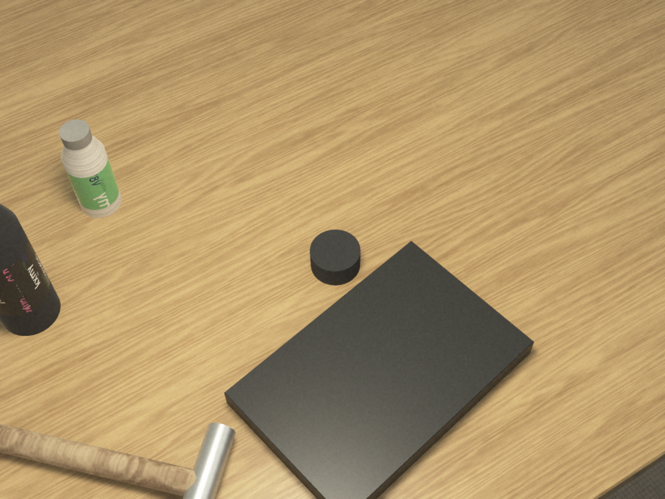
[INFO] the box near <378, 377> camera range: 83.2cm
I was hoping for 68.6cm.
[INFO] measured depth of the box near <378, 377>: 83.2cm
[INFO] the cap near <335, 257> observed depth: 90.7cm
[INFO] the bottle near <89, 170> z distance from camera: 91.1cm
